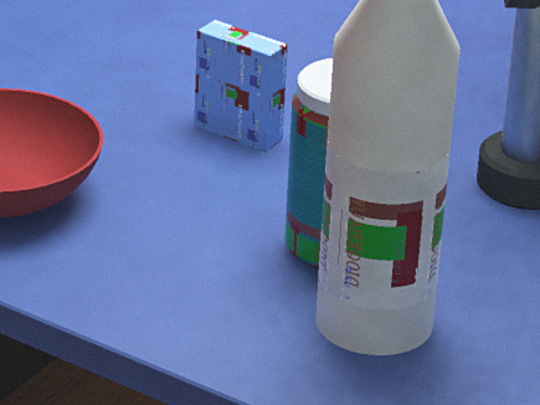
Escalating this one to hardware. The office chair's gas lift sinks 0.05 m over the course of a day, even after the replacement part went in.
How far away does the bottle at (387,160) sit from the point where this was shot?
1.56 m
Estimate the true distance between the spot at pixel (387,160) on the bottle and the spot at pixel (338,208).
0.06 m
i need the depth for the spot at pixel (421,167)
1.57 m
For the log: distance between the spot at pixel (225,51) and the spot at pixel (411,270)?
0.34 m
